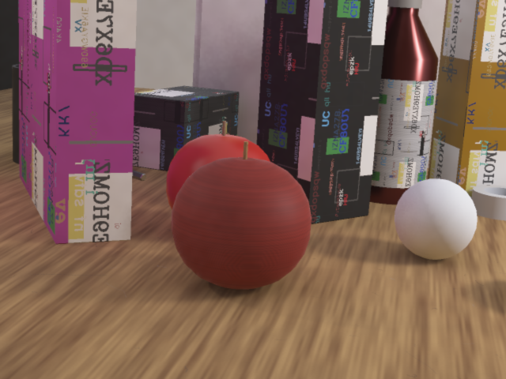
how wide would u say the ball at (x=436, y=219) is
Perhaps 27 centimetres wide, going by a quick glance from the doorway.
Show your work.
Distance ≈ 56.3 cm
Endpoints: (406, 190), (464, 247)
Size in the image = √((464 − 406)² + (247 − 190)²) = 81 px
Focal length ≈ 840 px
True size = distance × size in the image ÷ focal length = 56.3 × 81 ÷ 840 = 5.4 cm
